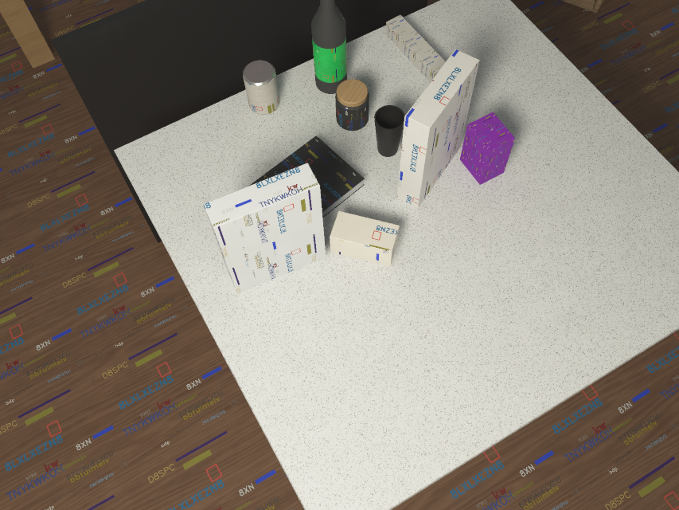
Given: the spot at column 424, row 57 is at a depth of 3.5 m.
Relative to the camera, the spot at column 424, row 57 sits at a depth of 3.5 m.
